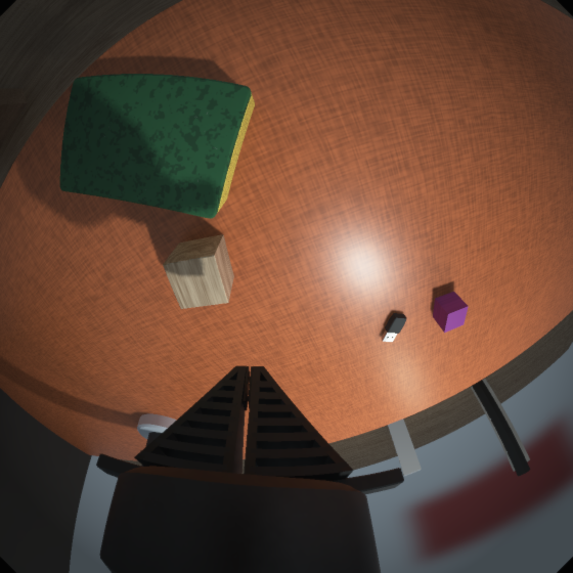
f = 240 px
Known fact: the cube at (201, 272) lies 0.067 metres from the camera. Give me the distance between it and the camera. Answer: 0.067 metres
